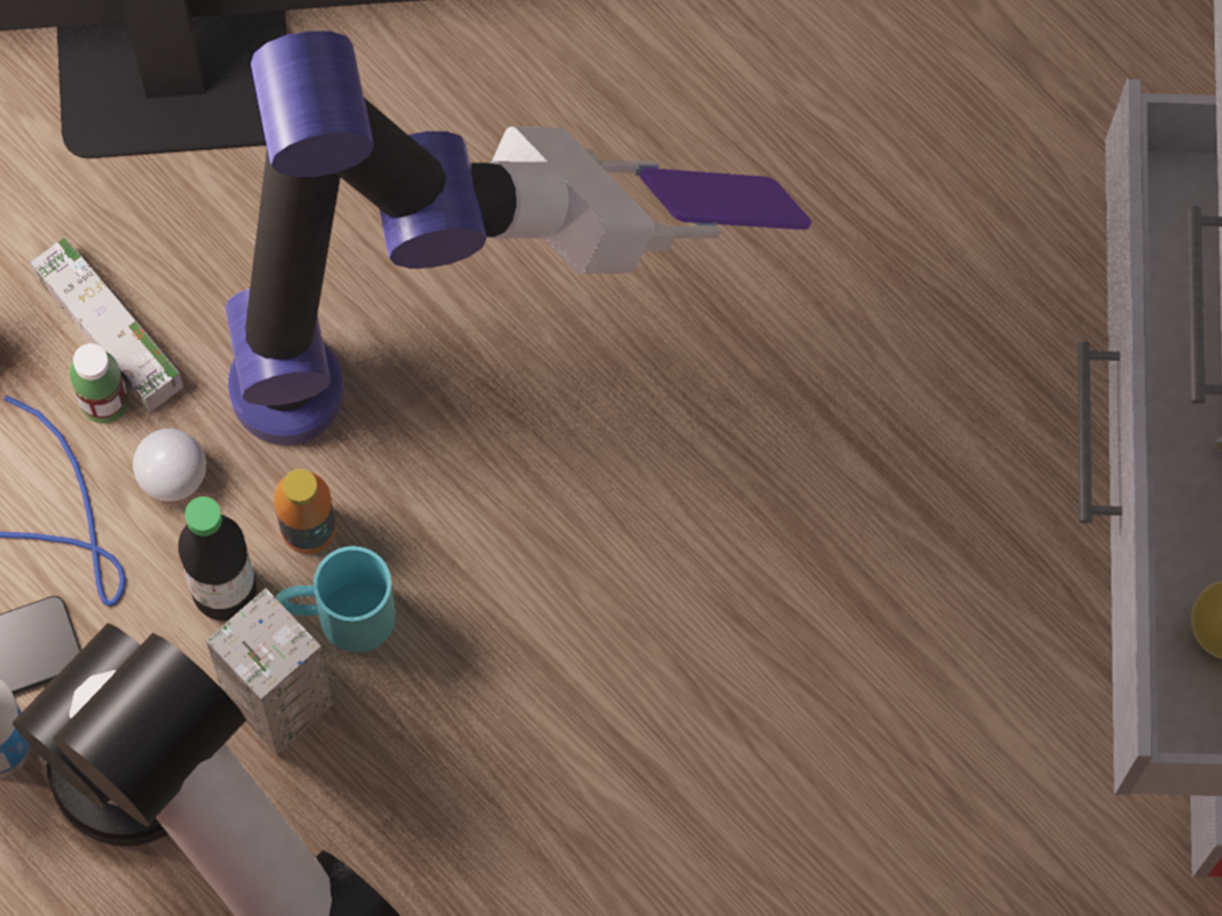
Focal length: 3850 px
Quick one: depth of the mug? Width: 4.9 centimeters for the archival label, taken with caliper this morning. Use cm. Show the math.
Actual span: about 8.9 cm
Edges: (317, 568), (387, 637)
Span in the image = sqrt((387 - 317)^2 + (637 - 568)^2) = 98 px
Depth = focal length * actual span / span in the image = 3850 * 8.9 / 98 = 349.6 cm
